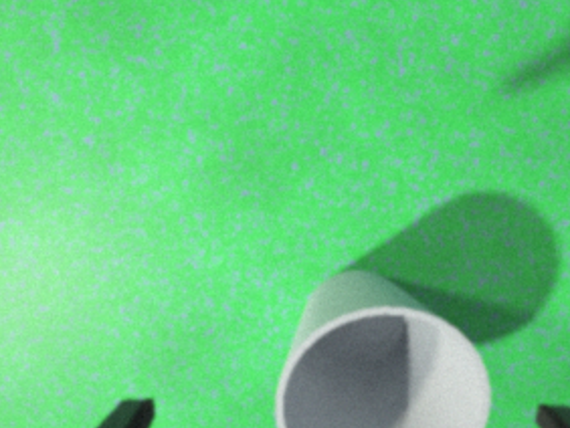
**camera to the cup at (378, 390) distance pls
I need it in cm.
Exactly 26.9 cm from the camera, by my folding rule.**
26.9 cm

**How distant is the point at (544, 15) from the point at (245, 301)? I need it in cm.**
22.9 cm

